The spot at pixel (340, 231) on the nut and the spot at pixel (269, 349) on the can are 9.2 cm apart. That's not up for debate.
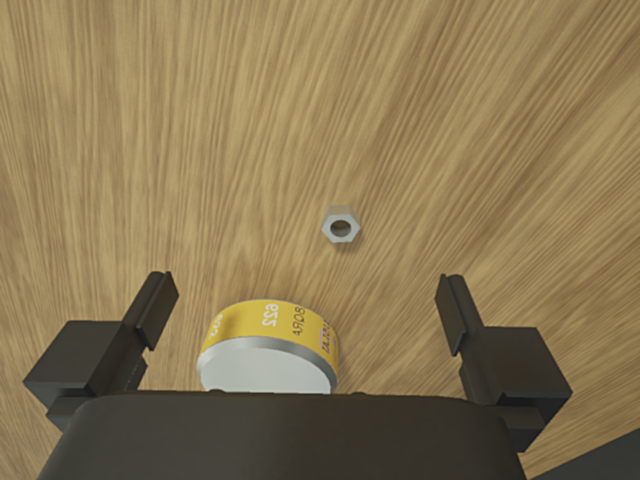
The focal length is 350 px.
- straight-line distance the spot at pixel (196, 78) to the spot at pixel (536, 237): 21.6 cm
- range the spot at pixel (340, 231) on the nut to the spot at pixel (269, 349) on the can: 9.2 cm
